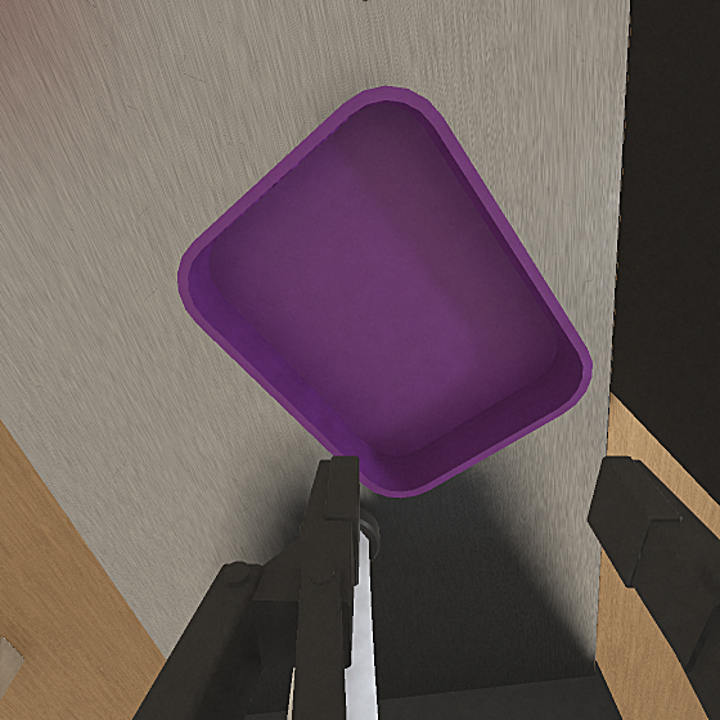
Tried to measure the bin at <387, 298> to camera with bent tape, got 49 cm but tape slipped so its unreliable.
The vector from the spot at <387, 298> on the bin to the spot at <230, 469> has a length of 24 cm.
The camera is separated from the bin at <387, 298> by 38 cm.
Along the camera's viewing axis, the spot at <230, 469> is 47 cm out.
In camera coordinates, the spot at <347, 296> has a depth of 38 cm.
